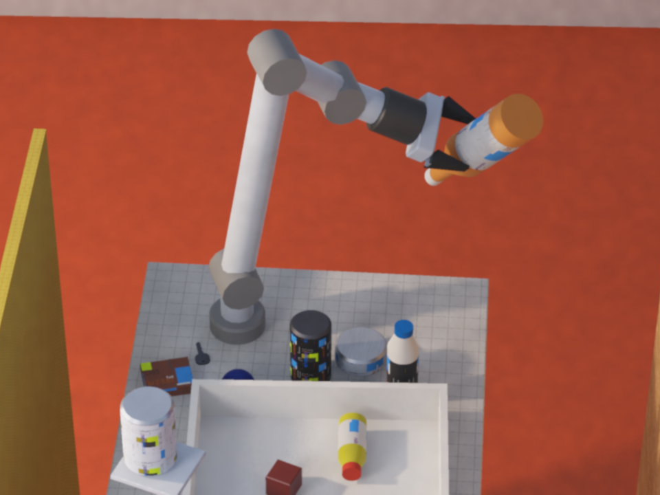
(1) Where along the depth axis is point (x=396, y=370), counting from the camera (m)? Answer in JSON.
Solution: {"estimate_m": 4.11}
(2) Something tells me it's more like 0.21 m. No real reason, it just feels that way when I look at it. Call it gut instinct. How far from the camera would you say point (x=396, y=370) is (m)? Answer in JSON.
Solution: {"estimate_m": 4.11}
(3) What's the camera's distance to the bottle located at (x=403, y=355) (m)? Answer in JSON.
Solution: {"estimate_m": 4.09}
